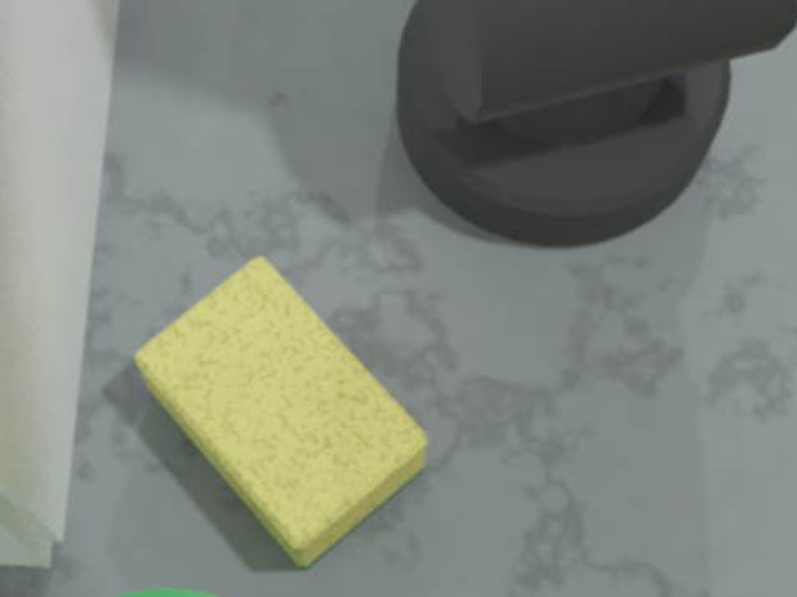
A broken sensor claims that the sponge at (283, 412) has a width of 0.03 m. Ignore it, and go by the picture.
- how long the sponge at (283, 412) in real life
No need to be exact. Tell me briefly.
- Estimated 0.09 m.
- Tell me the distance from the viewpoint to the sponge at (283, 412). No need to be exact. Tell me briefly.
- About 0.46 m.
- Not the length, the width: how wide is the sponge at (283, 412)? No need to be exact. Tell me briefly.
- Close to 0.06 m.
